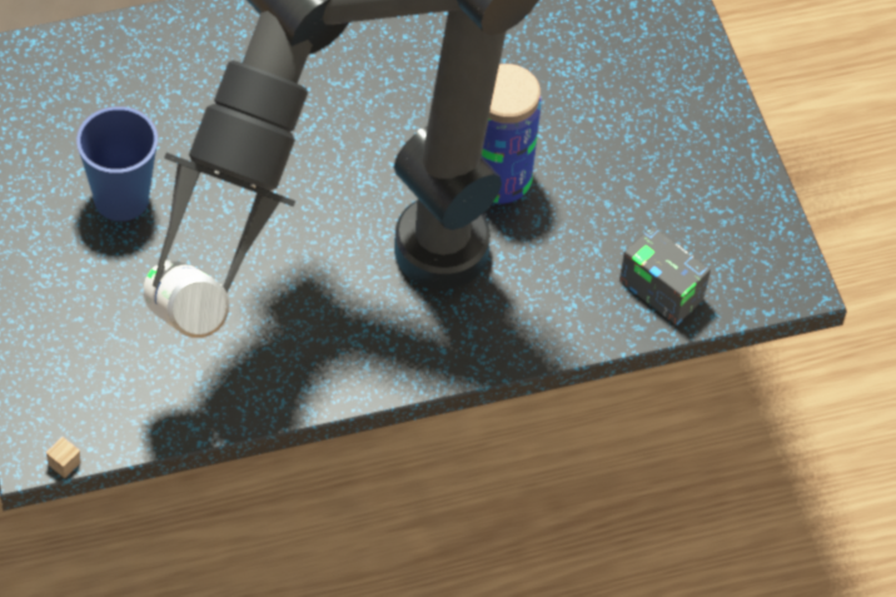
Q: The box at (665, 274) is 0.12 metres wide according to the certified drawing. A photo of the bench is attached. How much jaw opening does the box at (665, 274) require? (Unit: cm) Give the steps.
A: Real size = 12.0 cm (given)
No estimate is needed, so the answer is 12.0 cm.
